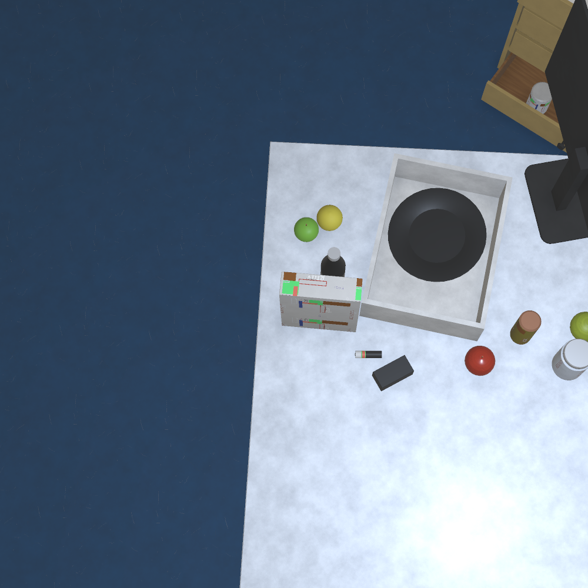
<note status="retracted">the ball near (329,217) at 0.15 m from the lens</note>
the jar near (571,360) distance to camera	2.64 m
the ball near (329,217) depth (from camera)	2.82 m
